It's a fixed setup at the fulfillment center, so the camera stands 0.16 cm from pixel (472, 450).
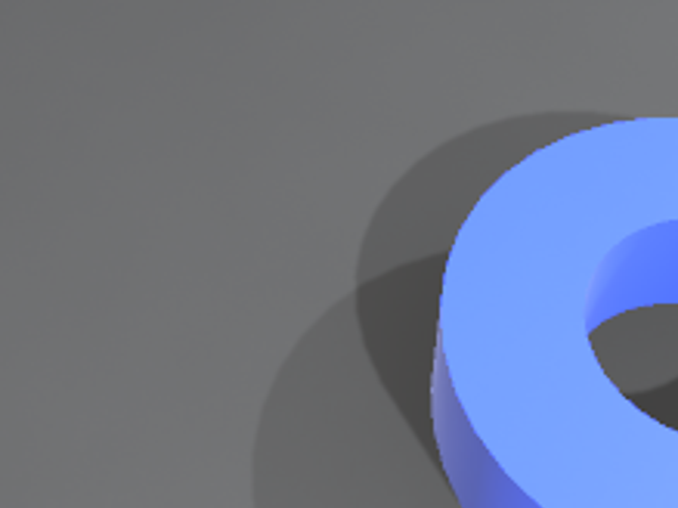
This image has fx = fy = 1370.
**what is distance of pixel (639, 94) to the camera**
0.21m

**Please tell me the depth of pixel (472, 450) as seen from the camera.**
I think there's been a mix-up: it looks like 0.157m, not 0.16 cm.

